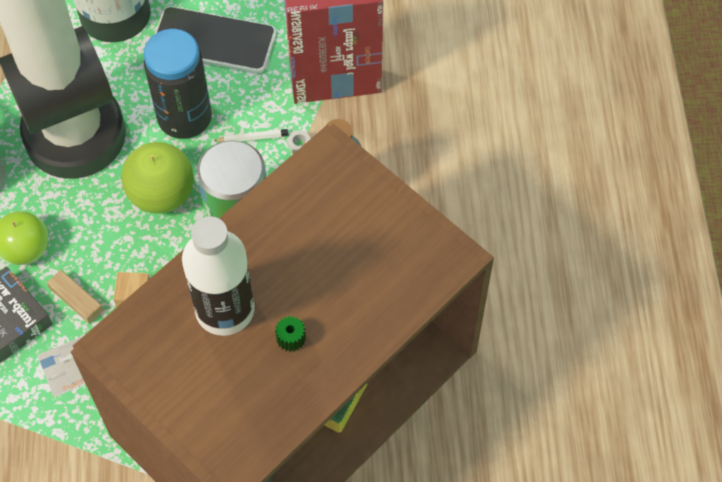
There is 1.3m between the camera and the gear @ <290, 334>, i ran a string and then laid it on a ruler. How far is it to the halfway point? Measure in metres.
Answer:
That would be 0.65m.
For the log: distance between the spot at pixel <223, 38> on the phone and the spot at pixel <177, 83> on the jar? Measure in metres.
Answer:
0.19m
